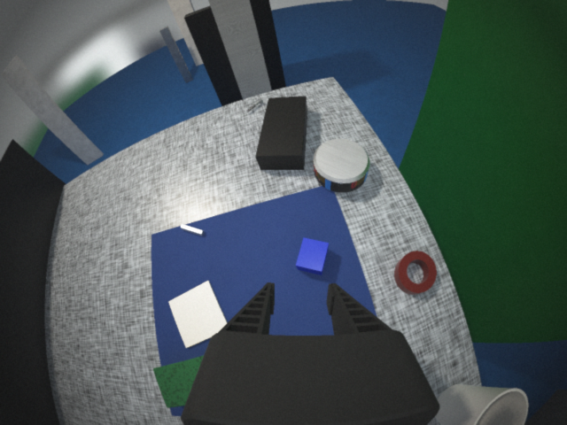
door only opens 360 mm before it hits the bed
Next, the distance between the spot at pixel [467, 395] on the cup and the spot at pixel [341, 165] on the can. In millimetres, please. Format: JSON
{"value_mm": 346}
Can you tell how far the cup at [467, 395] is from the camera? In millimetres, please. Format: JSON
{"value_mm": 148}
